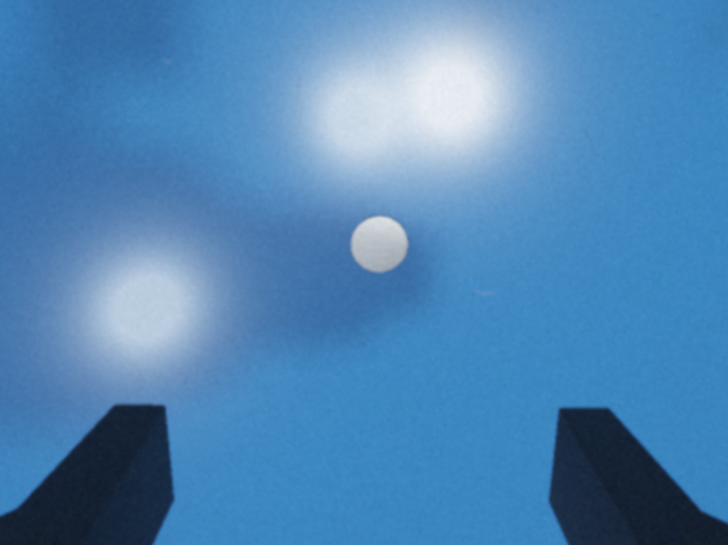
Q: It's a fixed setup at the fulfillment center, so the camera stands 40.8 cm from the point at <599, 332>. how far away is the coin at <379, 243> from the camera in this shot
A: 38.7 cm
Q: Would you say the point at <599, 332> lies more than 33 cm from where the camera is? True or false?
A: true
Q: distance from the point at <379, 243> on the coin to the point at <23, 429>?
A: 25.7 cm
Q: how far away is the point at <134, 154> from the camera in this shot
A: 37.3 cm
